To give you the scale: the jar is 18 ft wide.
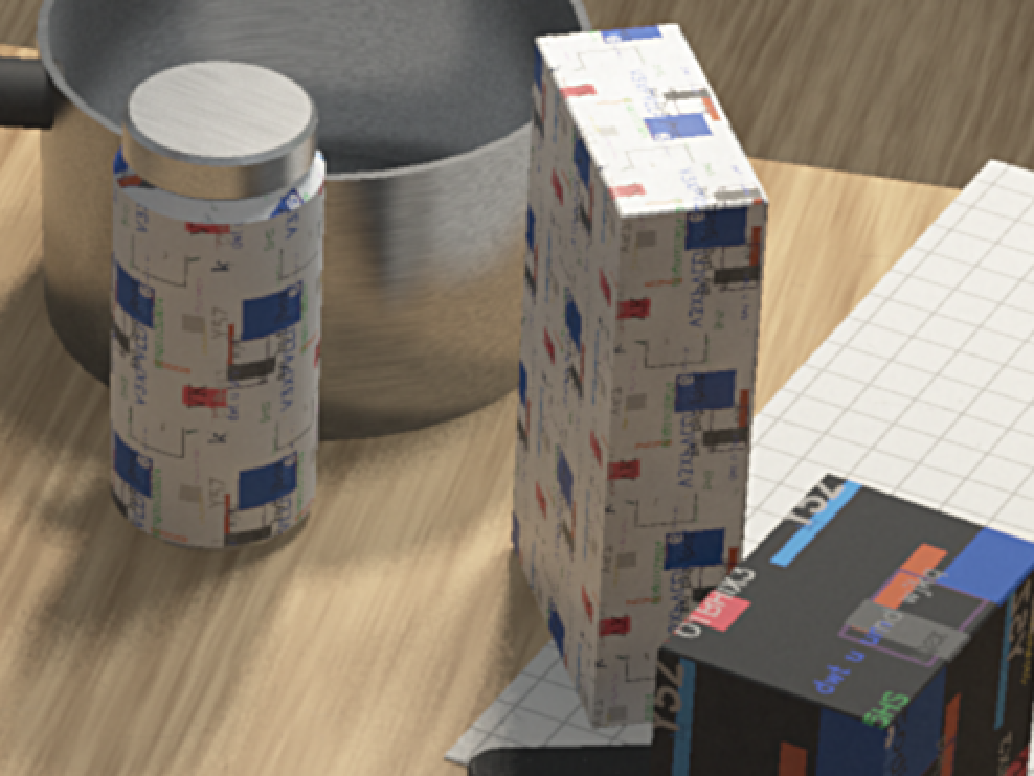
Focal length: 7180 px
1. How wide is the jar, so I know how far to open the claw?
It looks closer to 0.2 ft, so I'd double-check that 18 ft.
